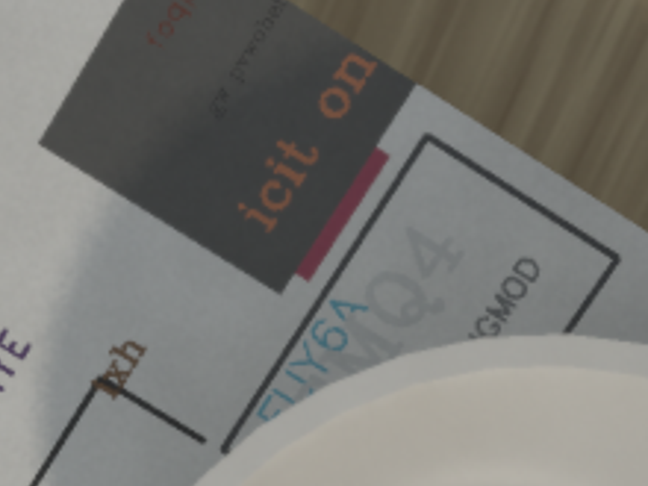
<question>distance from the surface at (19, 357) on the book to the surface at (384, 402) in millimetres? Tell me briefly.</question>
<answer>Around 43 millimeters, point to point.</answer>
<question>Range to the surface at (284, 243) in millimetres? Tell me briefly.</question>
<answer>It's roughly 142 millimeters from the lens.</answer>
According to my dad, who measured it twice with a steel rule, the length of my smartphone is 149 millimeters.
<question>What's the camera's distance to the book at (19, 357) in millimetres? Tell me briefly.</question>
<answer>Close to 141 millimeters.</answer>
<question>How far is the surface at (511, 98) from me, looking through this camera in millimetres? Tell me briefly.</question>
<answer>Roughly 168 millimeters from the viewpoint.</answer>
